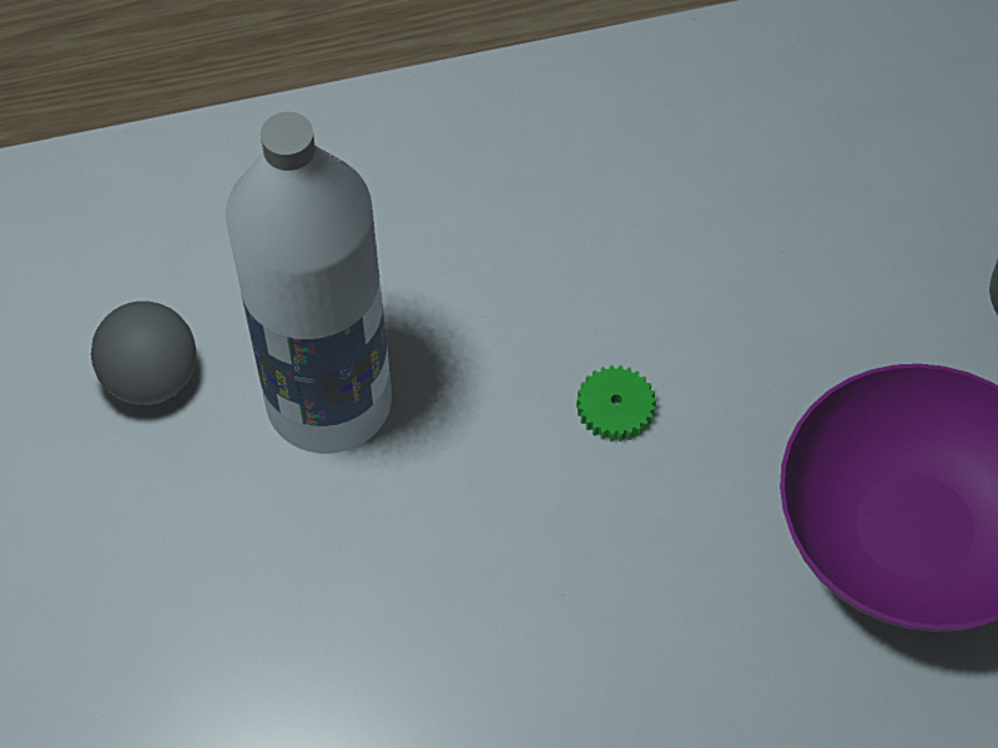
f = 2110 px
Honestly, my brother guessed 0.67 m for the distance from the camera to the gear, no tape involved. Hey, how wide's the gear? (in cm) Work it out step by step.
Depth: about 145.1 cm
Endpoints: (576, 403), (655, 403)
Size in the image = 655 - 576 = 79 px
Physical size = depth * size in the image / focal length = 145.1 * 79 / 2110 = 5.4 cm
